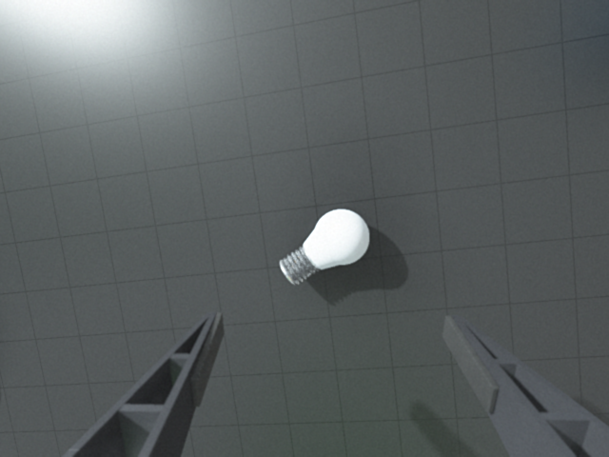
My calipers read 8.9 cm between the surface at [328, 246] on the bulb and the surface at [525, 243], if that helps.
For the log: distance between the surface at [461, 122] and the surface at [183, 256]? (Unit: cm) 14.6 cm
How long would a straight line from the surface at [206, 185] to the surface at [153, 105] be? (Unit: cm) 4.7 cm
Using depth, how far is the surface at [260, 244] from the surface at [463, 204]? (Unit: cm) 9.6 cm
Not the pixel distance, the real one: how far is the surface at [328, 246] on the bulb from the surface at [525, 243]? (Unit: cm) 8.9 cm
